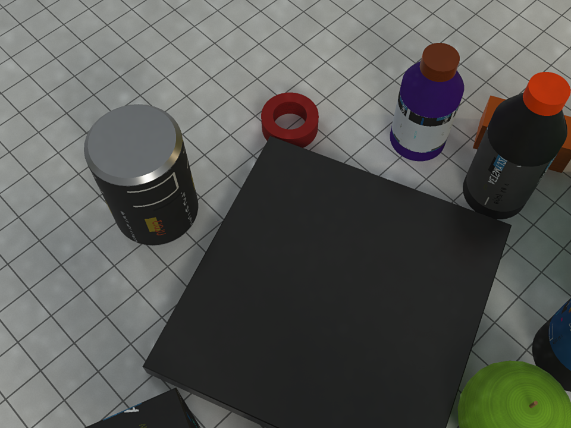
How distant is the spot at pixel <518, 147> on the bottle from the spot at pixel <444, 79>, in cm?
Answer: Somewhere around 8.3cm.
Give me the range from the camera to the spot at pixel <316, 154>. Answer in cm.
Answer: 60.9cm.
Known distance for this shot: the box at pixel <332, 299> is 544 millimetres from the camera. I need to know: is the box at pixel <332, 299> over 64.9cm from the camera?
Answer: No.
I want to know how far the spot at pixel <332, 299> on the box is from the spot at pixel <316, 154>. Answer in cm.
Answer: It comes to 13.9cm.
